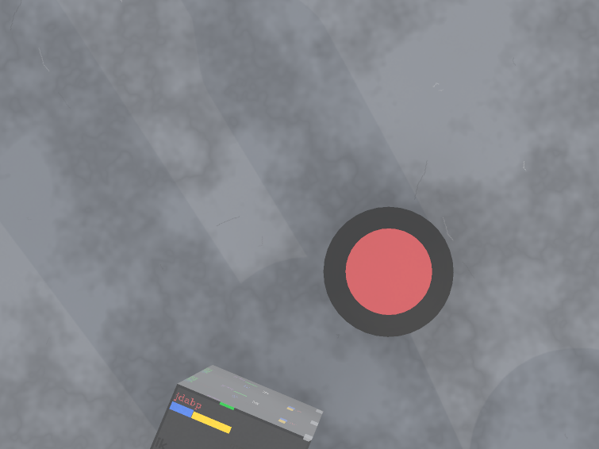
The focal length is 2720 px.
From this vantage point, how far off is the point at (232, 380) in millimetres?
1002 mm.
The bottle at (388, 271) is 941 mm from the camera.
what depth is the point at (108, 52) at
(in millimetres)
1051 mm.
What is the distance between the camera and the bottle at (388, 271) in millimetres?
941 mm.
